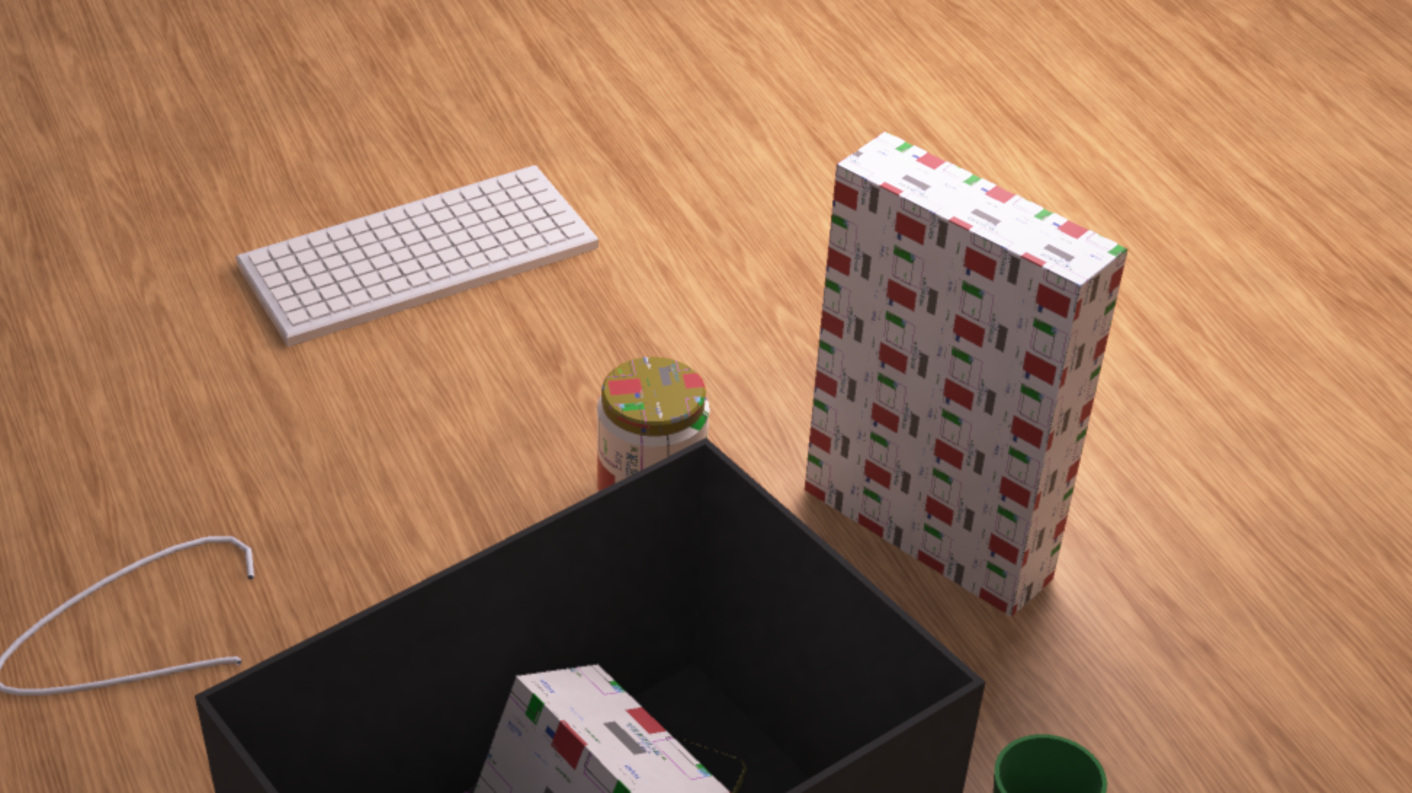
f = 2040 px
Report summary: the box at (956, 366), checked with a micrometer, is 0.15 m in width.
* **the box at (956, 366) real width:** 0.15 m
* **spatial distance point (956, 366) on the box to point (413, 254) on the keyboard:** 0.43 m
